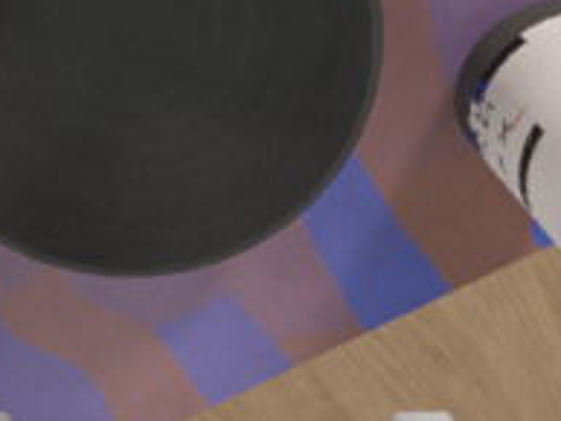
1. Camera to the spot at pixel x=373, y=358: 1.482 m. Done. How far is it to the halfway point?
0.741 m
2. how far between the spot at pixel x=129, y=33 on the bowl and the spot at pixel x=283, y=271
0.116 m
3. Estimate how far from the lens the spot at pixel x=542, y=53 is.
0.245 m
